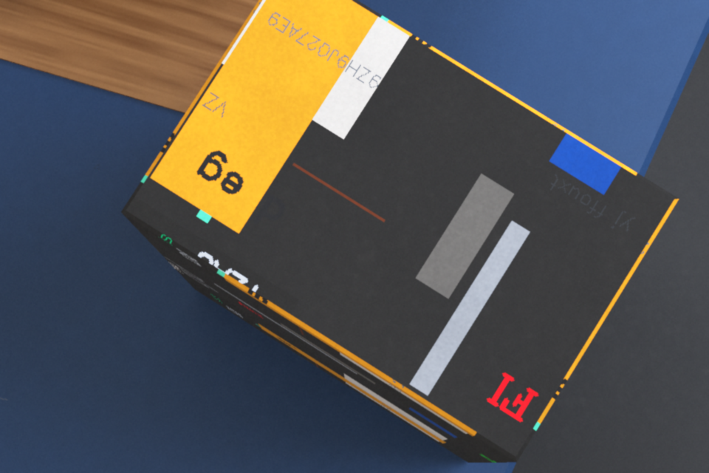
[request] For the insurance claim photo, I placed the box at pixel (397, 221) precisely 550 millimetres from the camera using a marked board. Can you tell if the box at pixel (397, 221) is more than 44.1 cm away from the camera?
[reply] Yes
